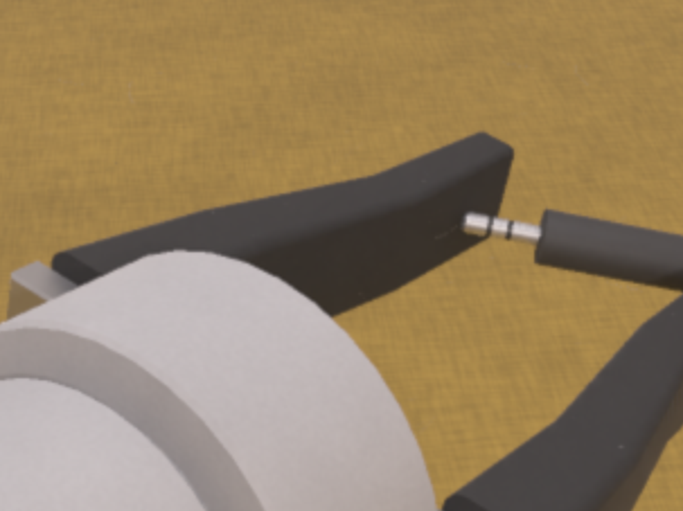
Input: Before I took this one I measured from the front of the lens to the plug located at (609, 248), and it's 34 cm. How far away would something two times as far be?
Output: 68 cm
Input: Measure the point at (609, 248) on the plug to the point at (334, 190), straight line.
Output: 5.5 cm
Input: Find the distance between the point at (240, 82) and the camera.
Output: 97.8 cm
